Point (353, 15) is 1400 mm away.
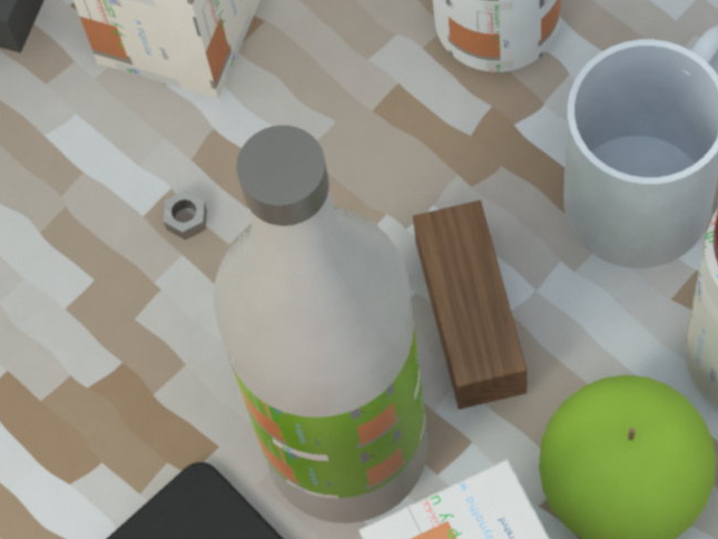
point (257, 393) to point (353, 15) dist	388 mm
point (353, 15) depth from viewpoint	1400 mm
